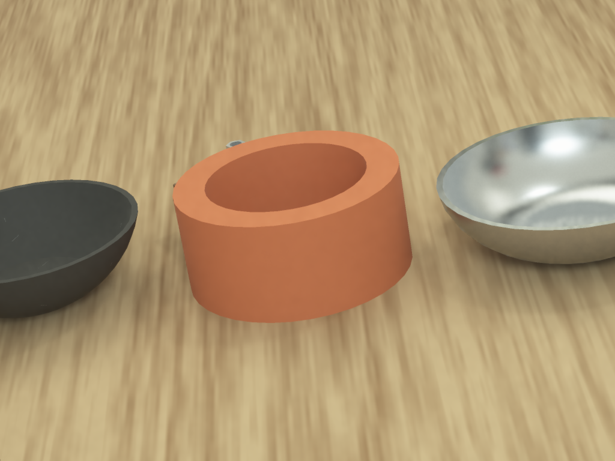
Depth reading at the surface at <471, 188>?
871mm
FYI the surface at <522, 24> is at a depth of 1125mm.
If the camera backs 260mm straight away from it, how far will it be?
1385mm
